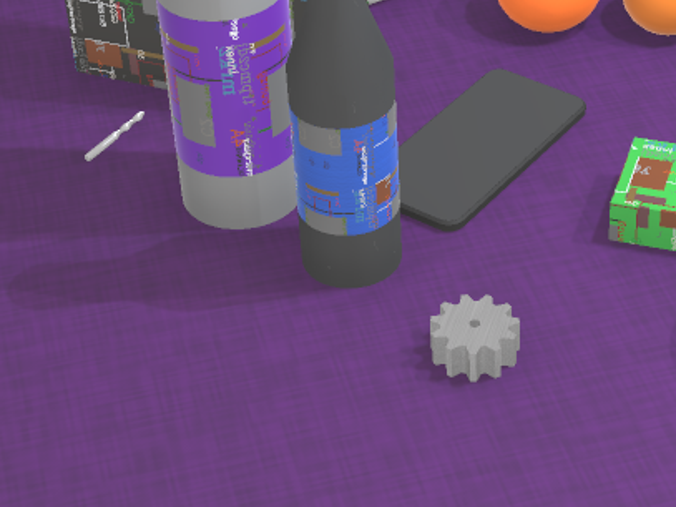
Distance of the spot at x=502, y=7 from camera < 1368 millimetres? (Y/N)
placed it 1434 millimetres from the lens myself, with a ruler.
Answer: N
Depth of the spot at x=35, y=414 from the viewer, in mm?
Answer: 1151 millimetres
